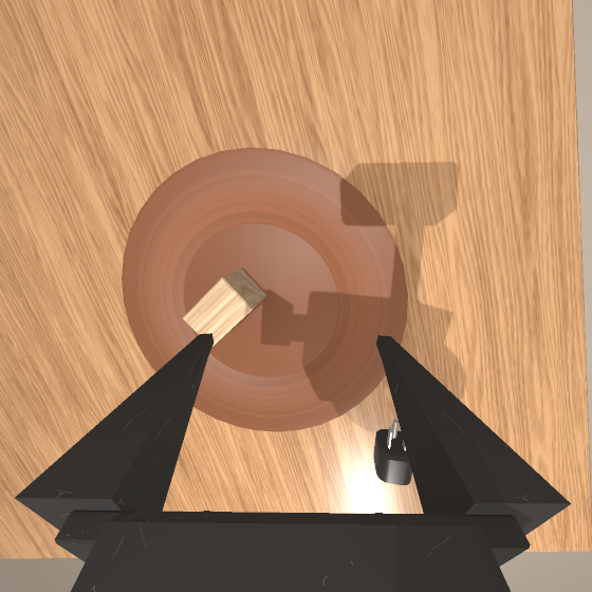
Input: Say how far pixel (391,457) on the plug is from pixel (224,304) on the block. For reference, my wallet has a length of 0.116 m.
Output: As the crow flies, pixel (391,457) on the plug to pixel (224,304) on the block is 0.181 m.
